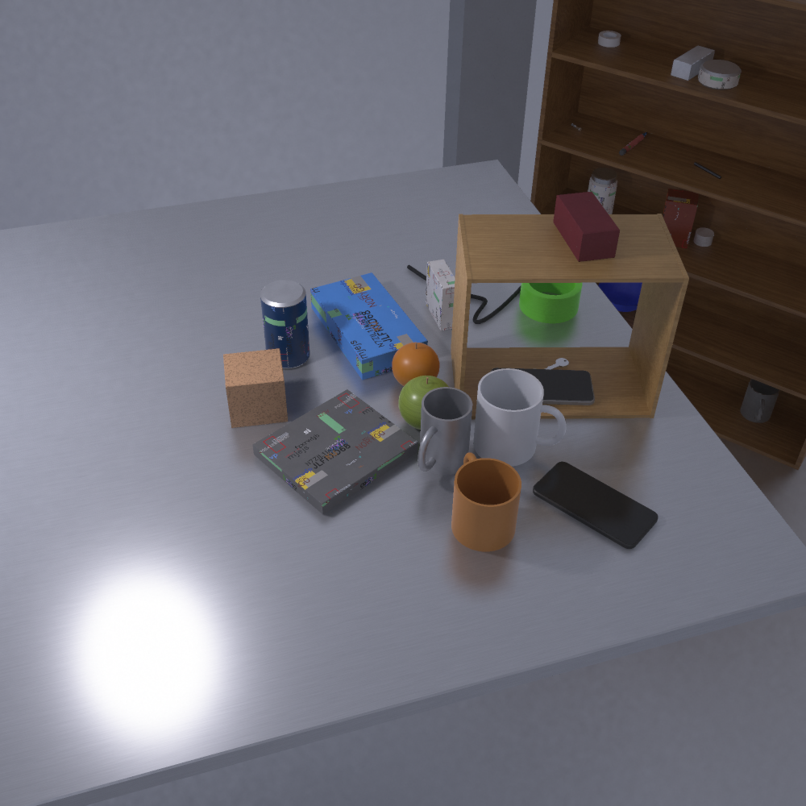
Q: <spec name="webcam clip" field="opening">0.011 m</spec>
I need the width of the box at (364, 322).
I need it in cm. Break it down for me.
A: Distance ≈ 149.9 cm
Edges: (335, 341), (394, 299)
Span in pixels = √((394 - 335)² + (341 - 299)²) = 72 px
Focal length ≈ 960 px
True span = distance × span in pixels / focal length = 149.9 × 72 / 960 = 11.2 cm
